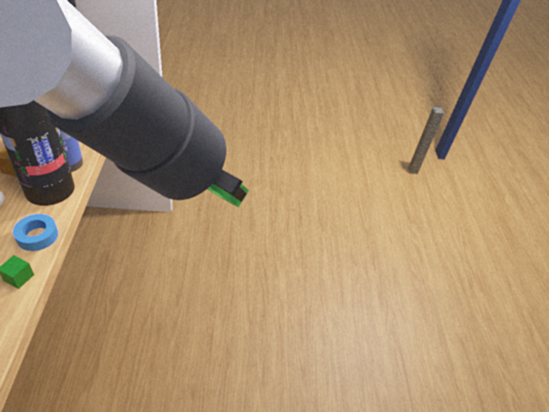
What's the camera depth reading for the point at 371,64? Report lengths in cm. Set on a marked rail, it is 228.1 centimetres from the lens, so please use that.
It's 228.1 centimetres away.

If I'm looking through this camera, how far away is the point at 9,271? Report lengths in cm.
That's 52.2 centimetres.

